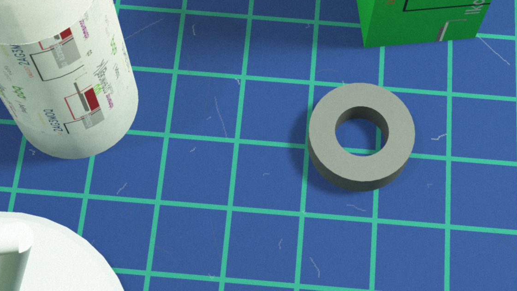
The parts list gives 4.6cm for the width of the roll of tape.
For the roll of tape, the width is 4.6cm.
